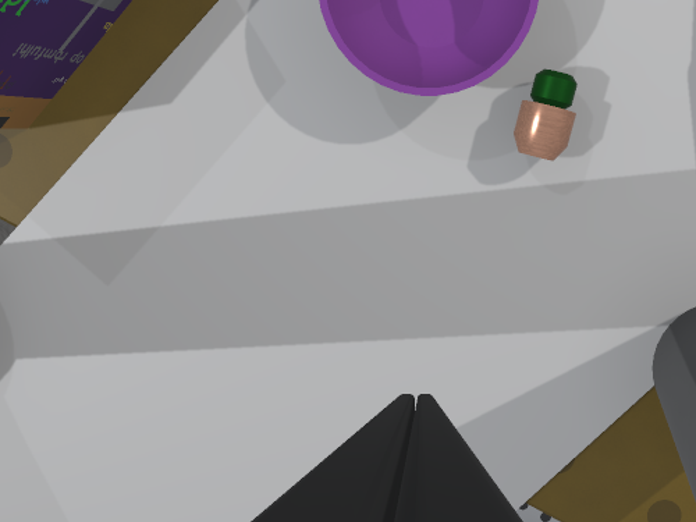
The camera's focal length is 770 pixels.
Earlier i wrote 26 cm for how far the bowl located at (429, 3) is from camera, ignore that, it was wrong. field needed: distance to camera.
Approximately 31.9 cm.
